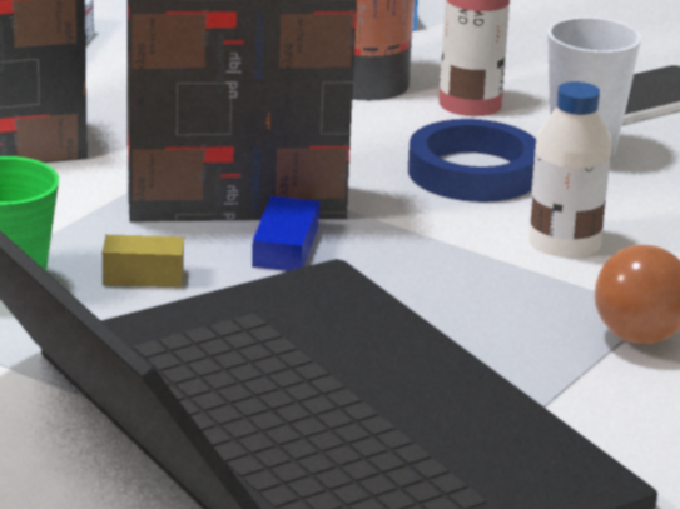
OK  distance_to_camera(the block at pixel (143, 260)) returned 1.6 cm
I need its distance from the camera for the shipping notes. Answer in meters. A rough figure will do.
1.6 cm can't be right. It looks like about 1.6 meters.
